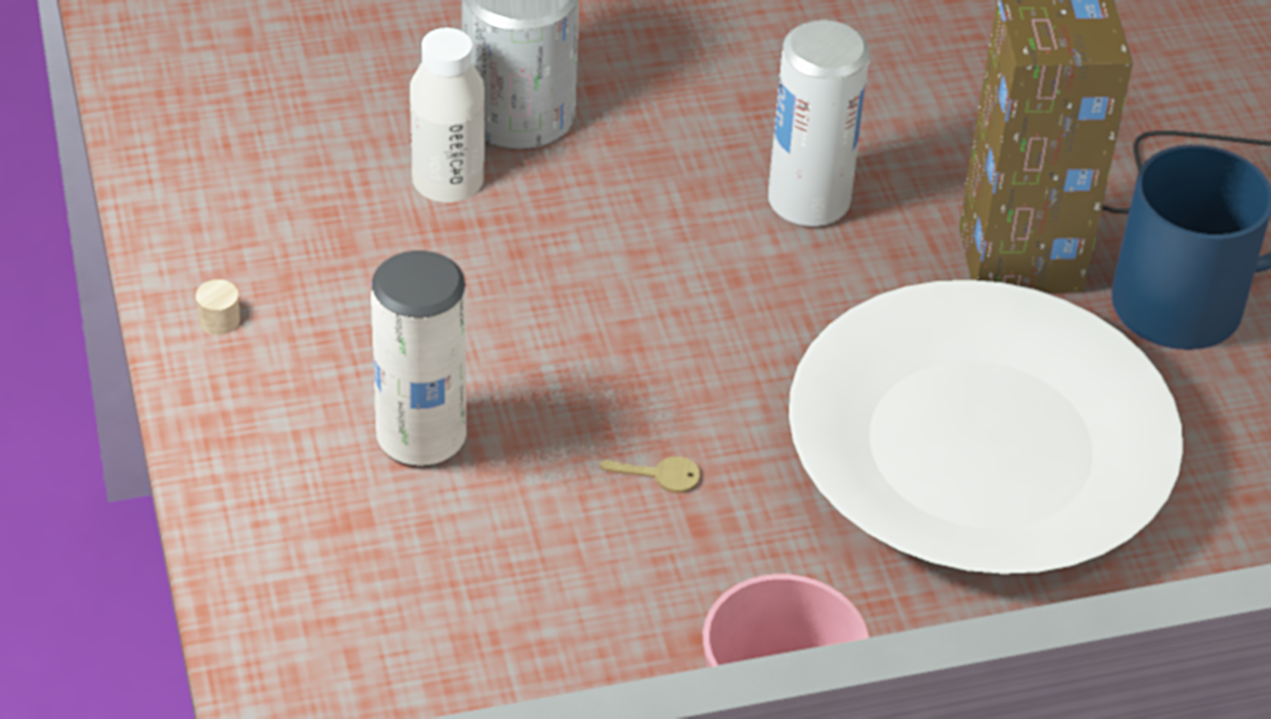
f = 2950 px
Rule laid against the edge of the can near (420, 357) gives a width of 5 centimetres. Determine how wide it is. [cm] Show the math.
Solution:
True span ≈ 5.0 cm (from the question)
So the width is 5.0 cm.
